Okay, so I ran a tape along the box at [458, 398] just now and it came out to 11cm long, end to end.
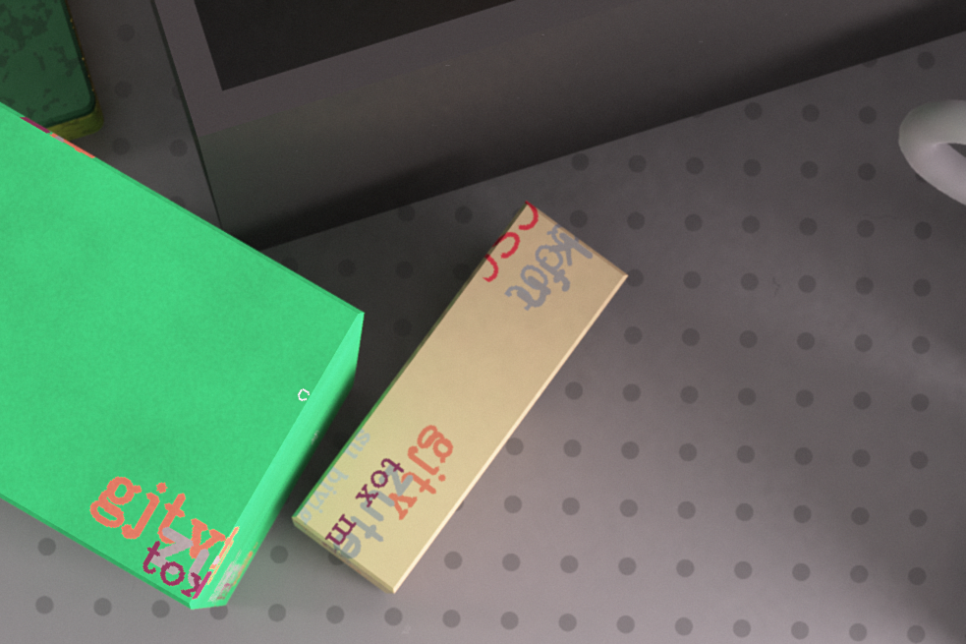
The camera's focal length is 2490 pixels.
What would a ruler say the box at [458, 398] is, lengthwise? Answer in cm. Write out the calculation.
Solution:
Physical size = 11.0 cm, as given
There's nothing to calculate: the length is 11.0 cm.
